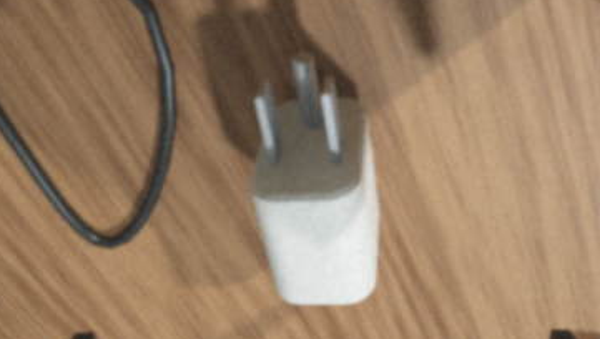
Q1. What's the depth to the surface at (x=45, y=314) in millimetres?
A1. 222 mm

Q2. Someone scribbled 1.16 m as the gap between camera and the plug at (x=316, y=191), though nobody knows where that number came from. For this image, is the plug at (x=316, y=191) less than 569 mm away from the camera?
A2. Yes

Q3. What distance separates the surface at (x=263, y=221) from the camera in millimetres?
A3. 133 mm

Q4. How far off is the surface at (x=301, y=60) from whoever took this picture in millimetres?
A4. 130 mm

